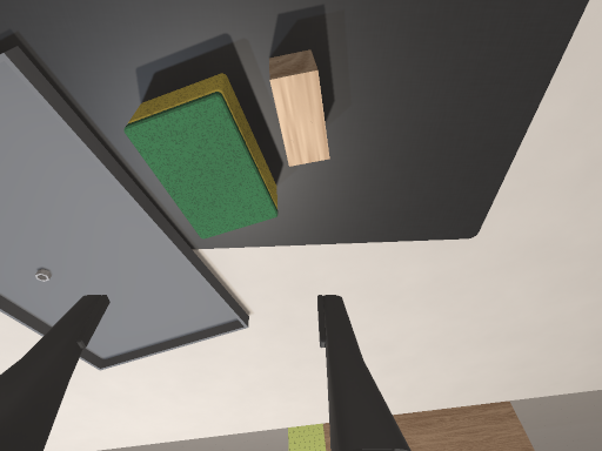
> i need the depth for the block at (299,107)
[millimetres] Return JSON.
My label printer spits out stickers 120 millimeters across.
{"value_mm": 193}
